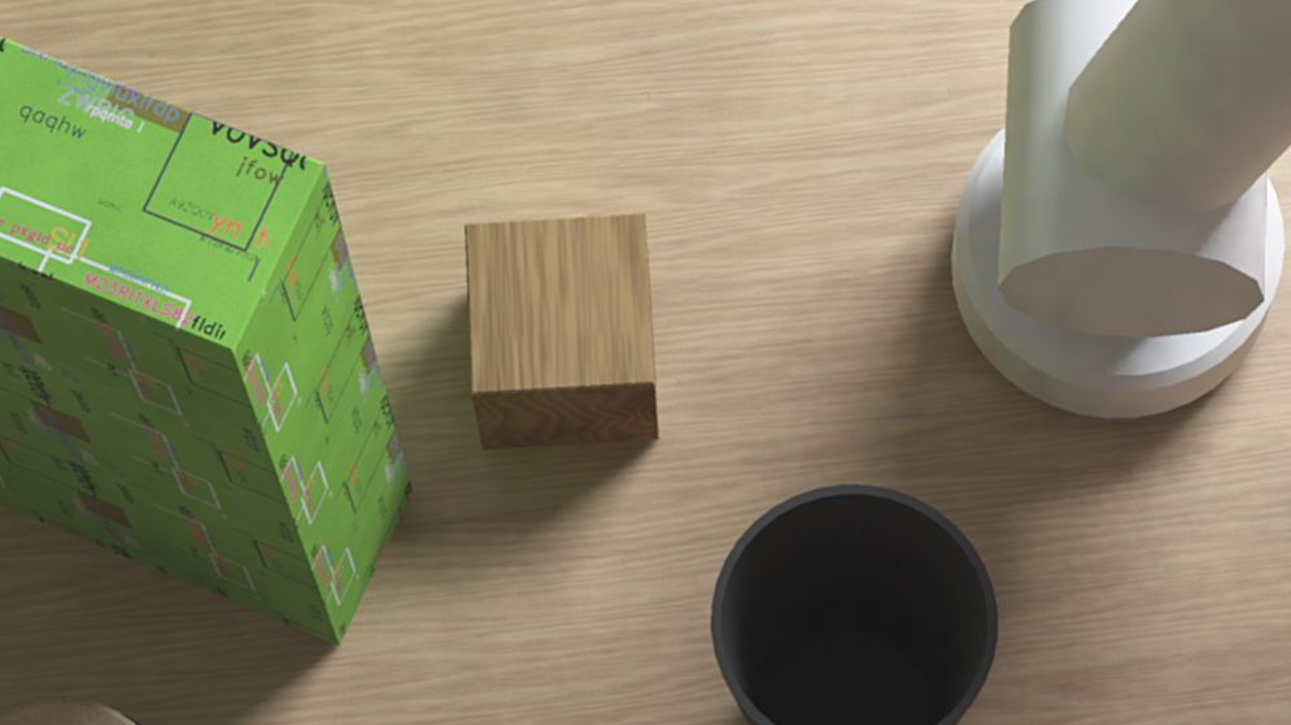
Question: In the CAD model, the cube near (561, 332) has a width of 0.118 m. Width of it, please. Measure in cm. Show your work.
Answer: Actual span ≈ 11.8 cm (your figure)
Answer: 11.8 cm
